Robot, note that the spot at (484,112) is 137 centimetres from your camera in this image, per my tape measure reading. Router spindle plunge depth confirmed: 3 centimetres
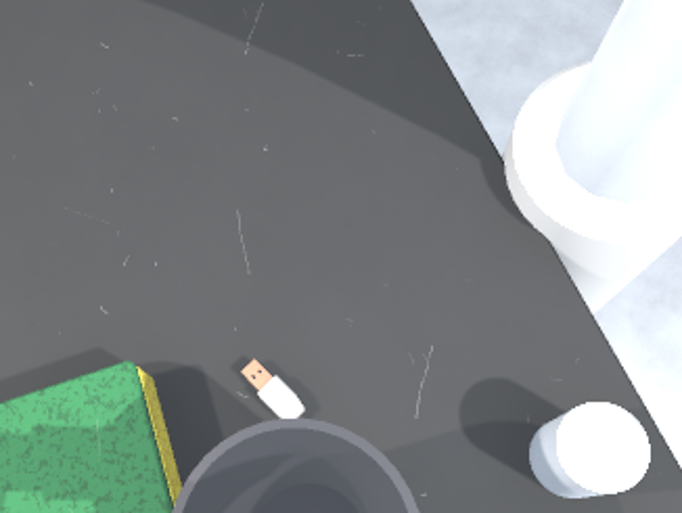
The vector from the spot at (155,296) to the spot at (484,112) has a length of 110 centimetres.
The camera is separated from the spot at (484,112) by 137 centimetres.
